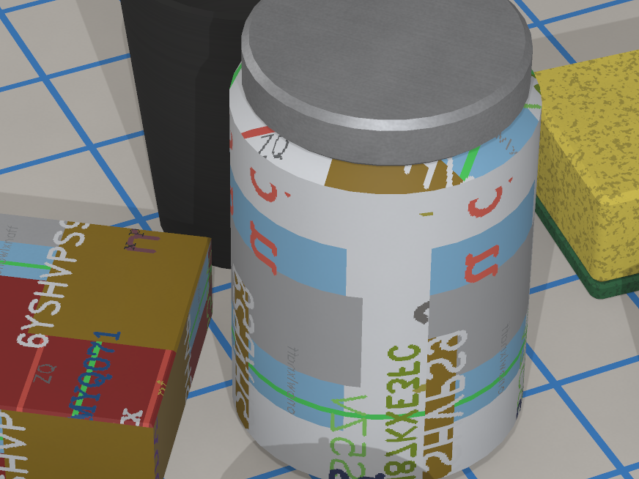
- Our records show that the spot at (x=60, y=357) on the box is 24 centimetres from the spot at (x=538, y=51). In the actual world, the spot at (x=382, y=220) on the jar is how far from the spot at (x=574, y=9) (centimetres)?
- about 26.8 centimetres
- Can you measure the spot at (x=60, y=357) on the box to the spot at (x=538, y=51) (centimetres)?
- 24 centimetres
